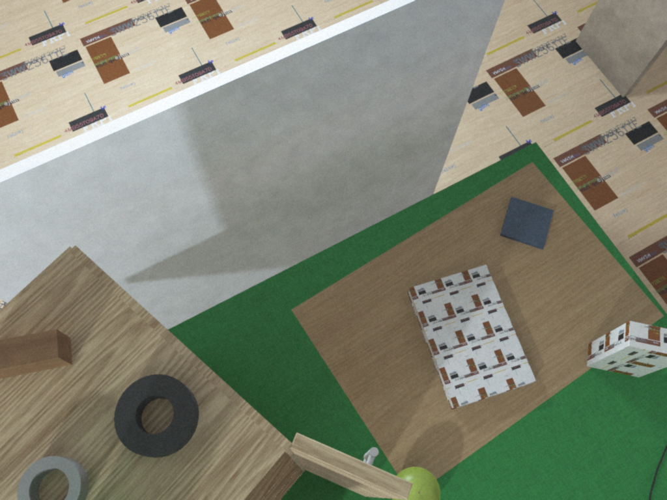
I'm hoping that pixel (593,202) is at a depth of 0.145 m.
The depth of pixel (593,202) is 2.036 m.
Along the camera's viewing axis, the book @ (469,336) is 1.142 m out.
